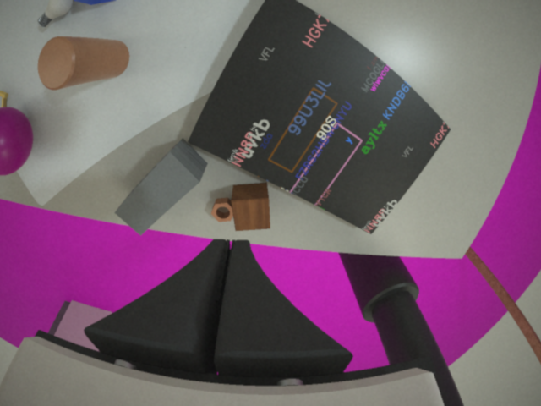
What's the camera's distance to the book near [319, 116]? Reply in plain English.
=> Close to 17.7cm.
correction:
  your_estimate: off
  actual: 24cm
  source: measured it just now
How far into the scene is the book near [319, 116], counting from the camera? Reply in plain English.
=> It's 24cm.
